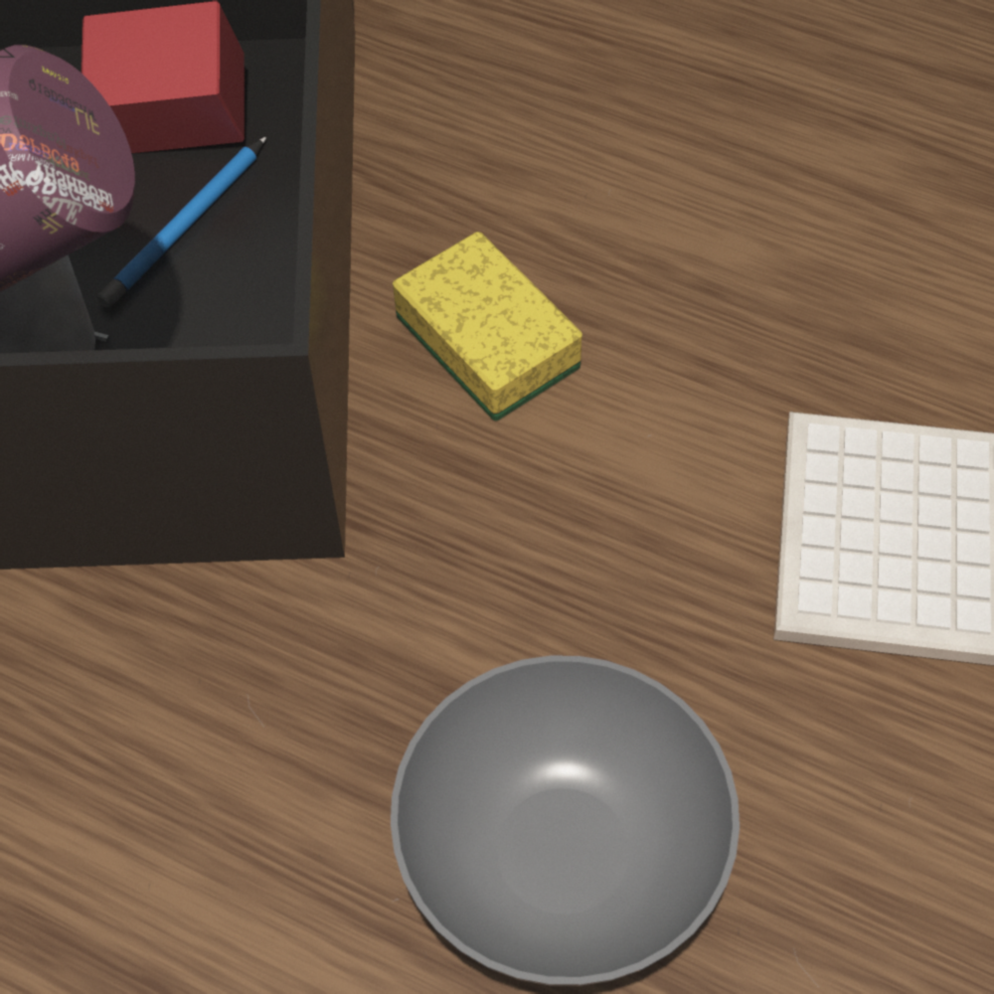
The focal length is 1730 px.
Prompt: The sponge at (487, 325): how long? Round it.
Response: It comes to about 10cm.

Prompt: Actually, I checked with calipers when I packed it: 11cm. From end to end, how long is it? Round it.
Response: The answer is 11cm.

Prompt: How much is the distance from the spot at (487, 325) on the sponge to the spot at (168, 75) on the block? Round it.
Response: 27cm

